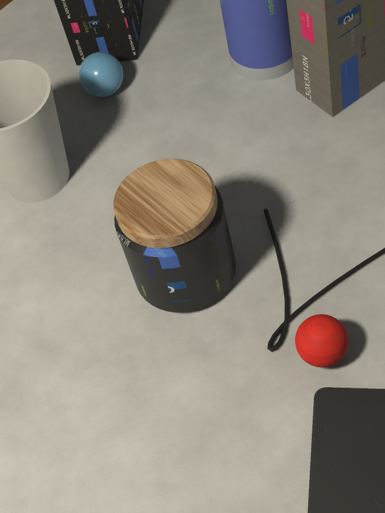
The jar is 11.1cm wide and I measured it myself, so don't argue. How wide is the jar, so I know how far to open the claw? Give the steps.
True size = 11.1 cm, as given
There's nothing to calculate: the width is 11.1 cm.
